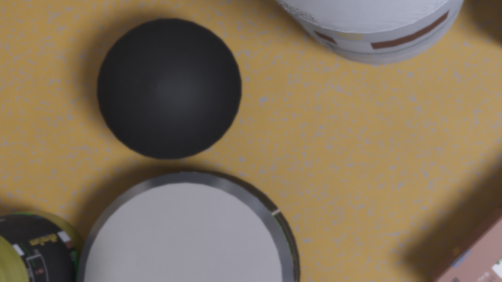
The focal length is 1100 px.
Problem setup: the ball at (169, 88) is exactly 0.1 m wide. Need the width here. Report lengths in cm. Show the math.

Actual size ~ 10.0 cm (your figure)
So the width is 10.0 cm.
